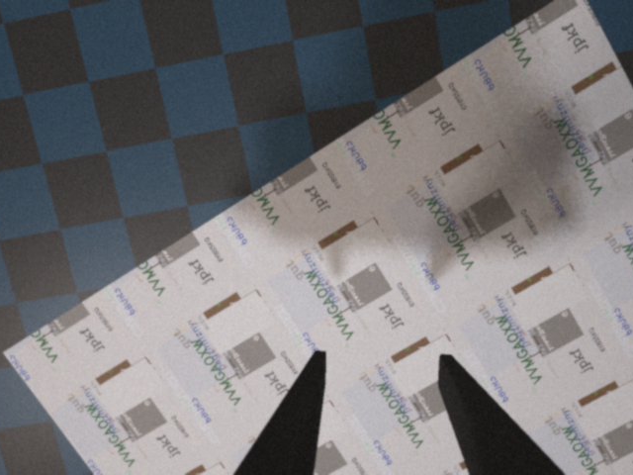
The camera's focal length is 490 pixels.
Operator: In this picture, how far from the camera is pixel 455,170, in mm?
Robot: Approximately 205 millimetres.
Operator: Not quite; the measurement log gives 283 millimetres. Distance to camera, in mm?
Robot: 283 millimetres.
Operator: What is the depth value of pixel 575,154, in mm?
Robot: Approximately 275 millimetres.
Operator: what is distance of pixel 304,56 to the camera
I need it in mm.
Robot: Approximately 281 millimetres.
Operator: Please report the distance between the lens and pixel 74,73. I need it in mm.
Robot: Approximately 295 millimetres.
